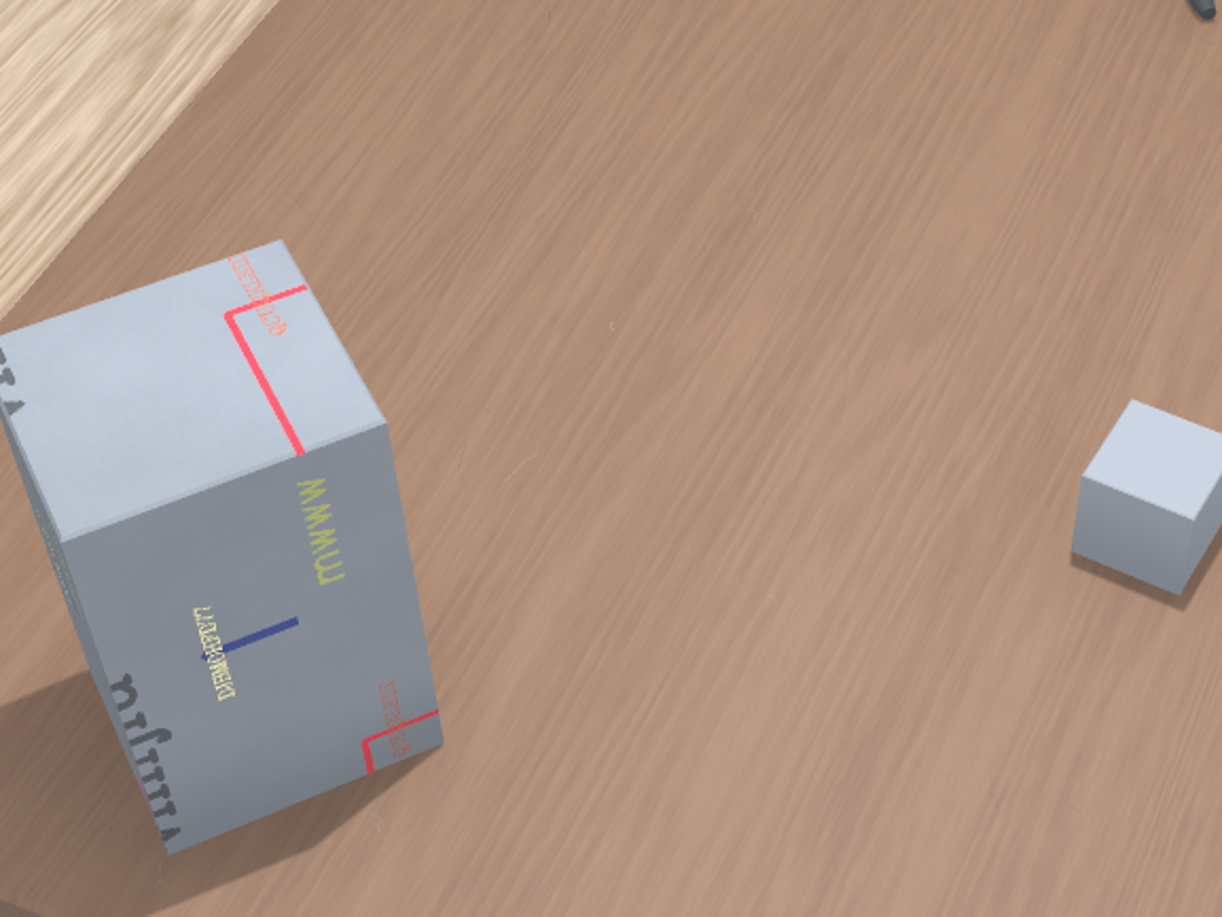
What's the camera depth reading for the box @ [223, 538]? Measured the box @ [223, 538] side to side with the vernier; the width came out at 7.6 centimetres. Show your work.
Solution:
Actual span = 7.6 cm (as stated)
Edges: (67, 601), (396, 484)
Span in pixels = √((396 − 67)² + (601 − 484)²) = 349 px
Focal length ≈ 2450 px
Distance = focal length × actual span ÷ span in pixels = 2450 × 7.6 ÷ 349 = 53.4 cm
